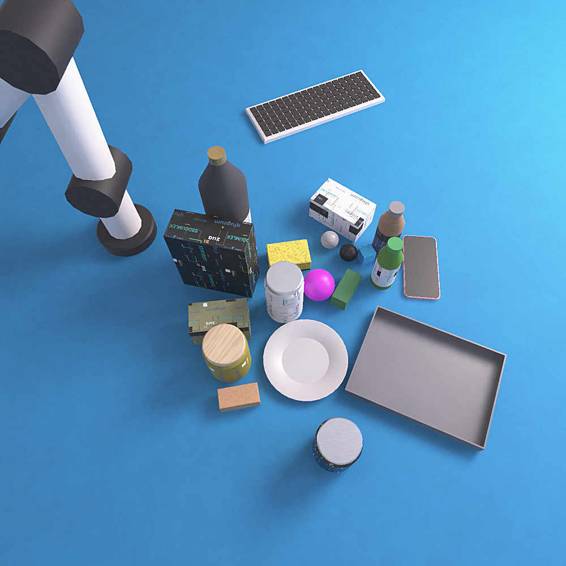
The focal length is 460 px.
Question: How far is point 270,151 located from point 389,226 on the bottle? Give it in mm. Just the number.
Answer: 421

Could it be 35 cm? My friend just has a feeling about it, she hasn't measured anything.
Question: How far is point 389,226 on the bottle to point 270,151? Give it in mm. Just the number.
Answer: 421

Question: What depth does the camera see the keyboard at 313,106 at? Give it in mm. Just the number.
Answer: 1228

